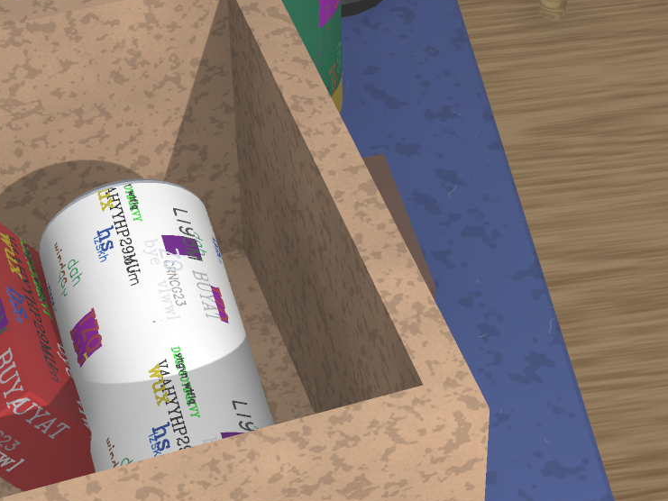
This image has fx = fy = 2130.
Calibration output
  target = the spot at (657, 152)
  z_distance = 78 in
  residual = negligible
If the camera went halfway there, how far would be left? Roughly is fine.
39 in

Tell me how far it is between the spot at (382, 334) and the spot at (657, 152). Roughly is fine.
57 in

